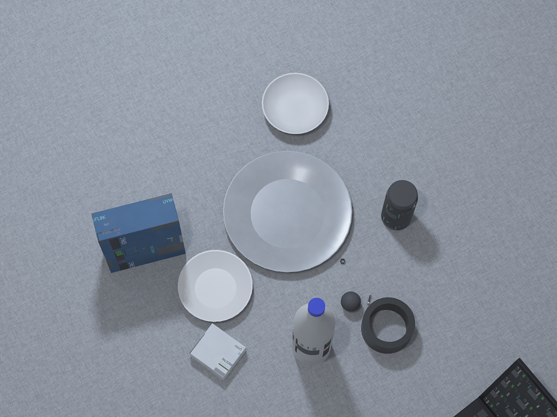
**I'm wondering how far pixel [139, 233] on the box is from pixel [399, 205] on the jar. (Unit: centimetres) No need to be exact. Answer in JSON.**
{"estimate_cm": 50}

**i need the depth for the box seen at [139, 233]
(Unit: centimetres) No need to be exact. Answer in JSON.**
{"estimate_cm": 233}

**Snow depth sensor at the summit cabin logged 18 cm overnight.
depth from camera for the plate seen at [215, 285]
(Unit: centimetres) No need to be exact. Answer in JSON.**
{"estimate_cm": 249}

